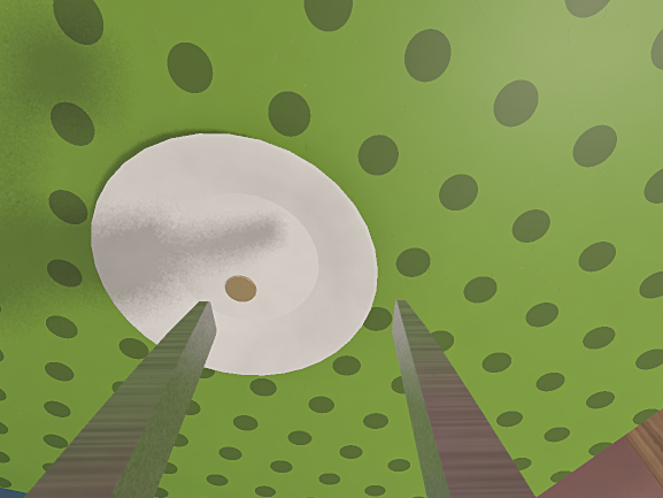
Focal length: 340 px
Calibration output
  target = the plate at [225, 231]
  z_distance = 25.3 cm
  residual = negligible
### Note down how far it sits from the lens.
No need to estimate: it's 25.3 cm.

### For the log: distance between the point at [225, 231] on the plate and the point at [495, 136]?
It comes to 19.6 cm.

